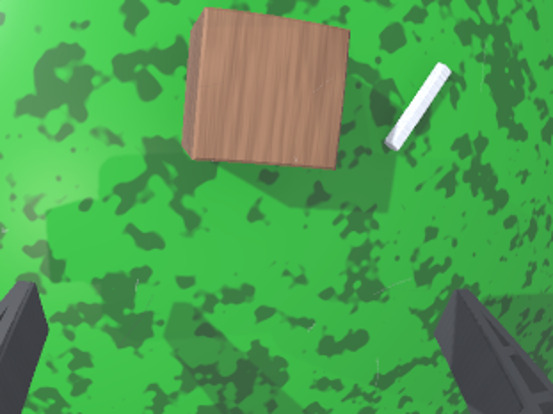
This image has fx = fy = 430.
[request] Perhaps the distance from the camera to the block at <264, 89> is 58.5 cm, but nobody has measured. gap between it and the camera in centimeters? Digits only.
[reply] 9.1
